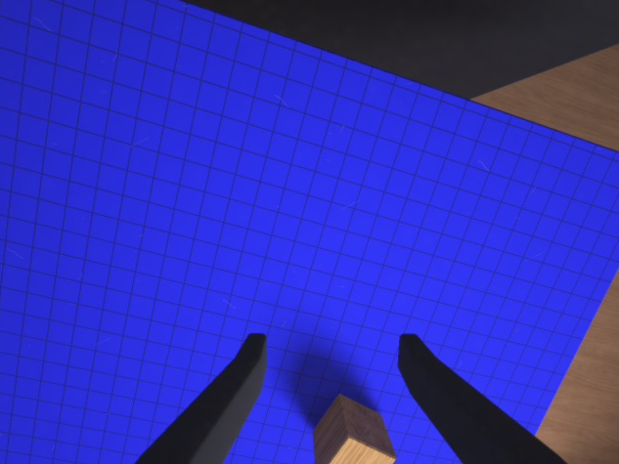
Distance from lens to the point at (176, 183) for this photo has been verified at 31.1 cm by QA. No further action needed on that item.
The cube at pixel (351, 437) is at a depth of 31.4 cm.
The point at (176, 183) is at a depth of 31.1 cm.
